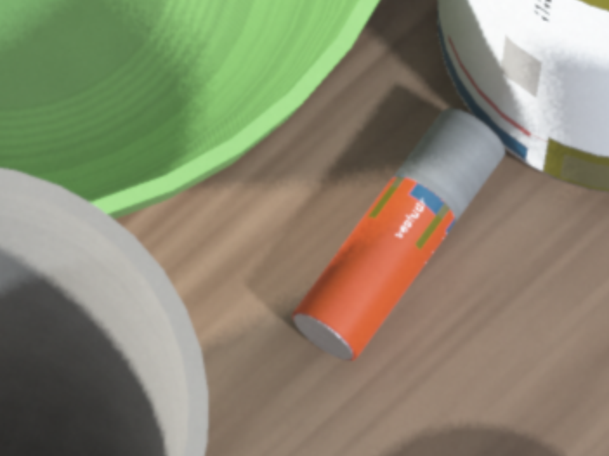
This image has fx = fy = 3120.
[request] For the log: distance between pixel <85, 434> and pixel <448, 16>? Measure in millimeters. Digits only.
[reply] 105
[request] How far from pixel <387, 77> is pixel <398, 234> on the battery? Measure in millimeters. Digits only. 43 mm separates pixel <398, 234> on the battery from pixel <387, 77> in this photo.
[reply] 43
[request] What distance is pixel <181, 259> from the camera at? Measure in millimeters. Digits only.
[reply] 608
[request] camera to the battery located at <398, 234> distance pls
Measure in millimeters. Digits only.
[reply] 594
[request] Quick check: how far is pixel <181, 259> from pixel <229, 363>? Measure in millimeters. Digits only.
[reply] 24
